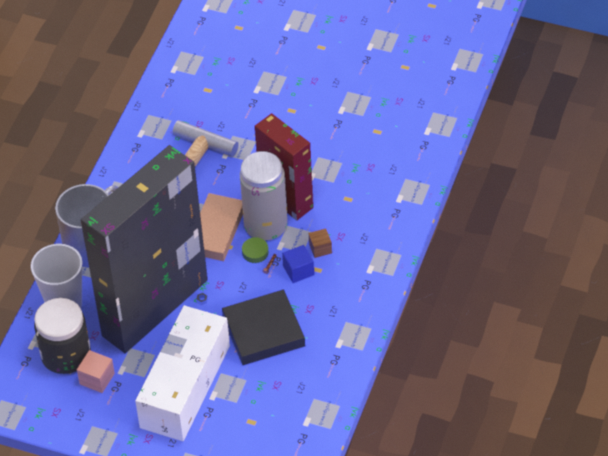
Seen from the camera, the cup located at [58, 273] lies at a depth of 350 centimeters.
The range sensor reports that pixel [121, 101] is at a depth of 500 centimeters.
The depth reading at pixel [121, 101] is 500 centimeters.
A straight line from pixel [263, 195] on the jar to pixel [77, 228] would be 31 centimeters long.
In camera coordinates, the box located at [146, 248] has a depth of 354 centimeters.
